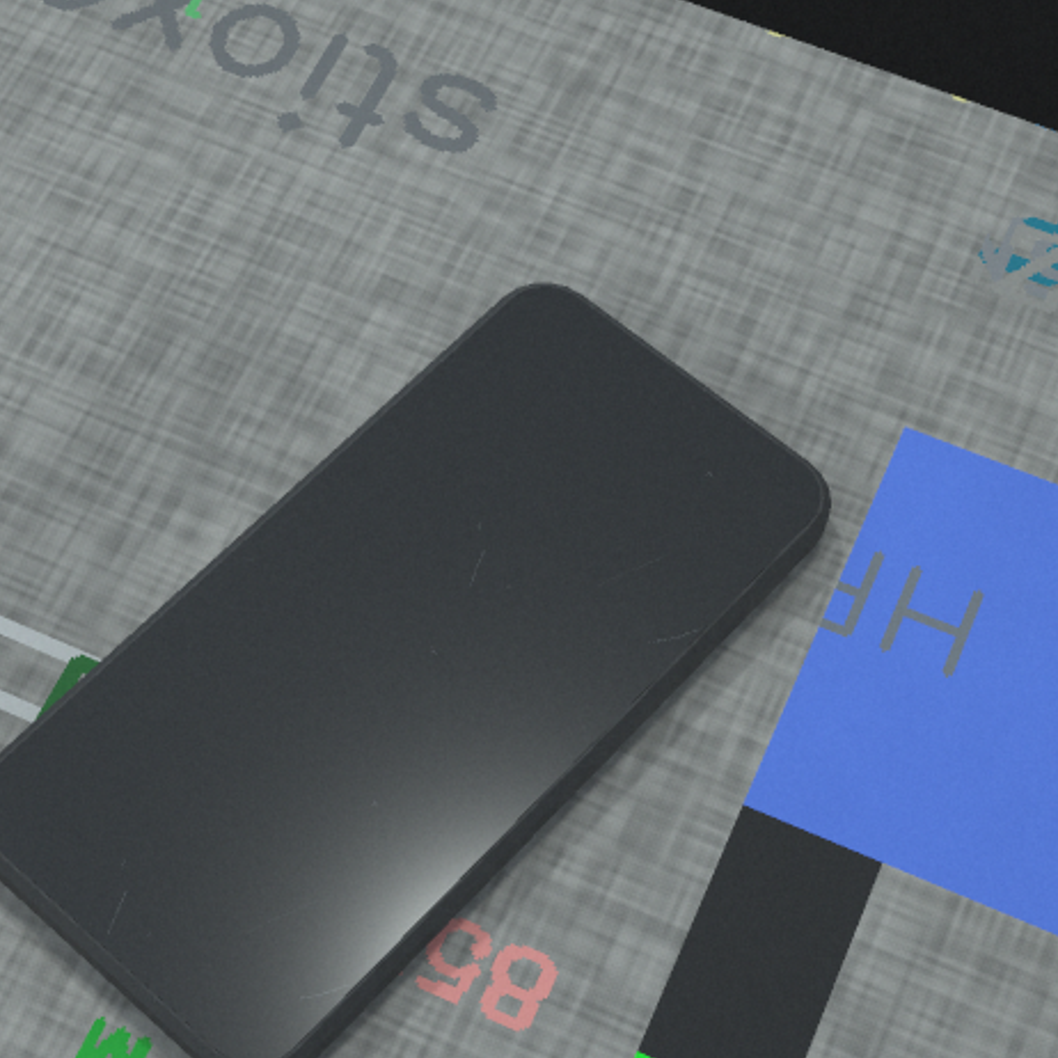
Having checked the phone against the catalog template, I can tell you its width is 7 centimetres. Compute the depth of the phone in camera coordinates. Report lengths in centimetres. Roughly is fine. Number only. 39
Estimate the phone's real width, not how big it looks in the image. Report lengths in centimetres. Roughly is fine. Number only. 7
